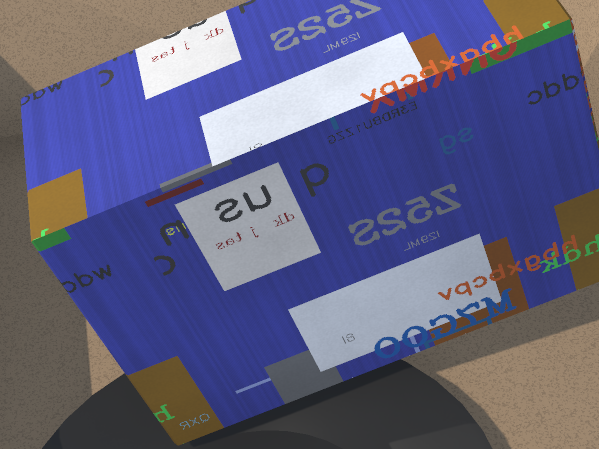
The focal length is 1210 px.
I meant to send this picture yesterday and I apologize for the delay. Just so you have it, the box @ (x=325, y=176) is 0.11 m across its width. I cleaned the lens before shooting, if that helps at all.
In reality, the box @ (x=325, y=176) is 0.11 m wide.
